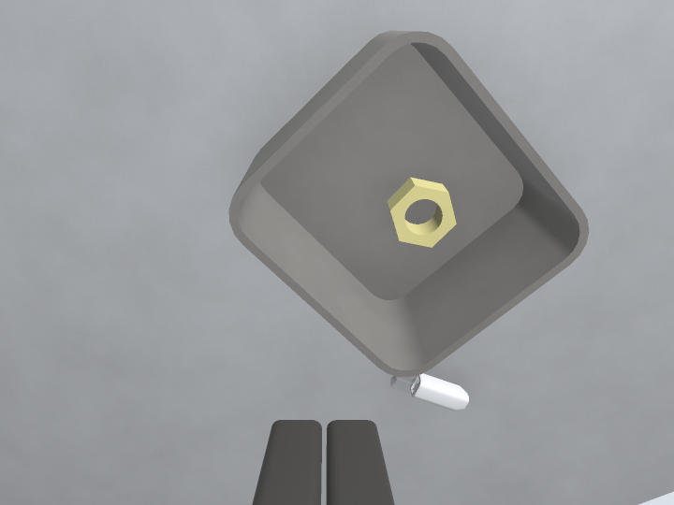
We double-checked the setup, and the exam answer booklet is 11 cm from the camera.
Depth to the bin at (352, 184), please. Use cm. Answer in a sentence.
Along the camera's viewing axis, the bin at (352, 184) is 29.3 cm out.
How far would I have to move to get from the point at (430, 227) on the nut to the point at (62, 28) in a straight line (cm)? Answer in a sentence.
Measured point to point, the point at (430, 227) on the nut and the point at (62, 28) are 21.4 cm apart.
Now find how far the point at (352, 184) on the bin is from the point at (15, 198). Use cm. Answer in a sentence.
In the real scene, the point at (352, 184) on the bin and the point at (15, 198) are separated by 18.9 cm, point to point.
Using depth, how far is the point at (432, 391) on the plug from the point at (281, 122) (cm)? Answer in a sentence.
The straight-line distance between the point at (432, 391) on the plug and the point at (281, 122) is 18.9 cm.
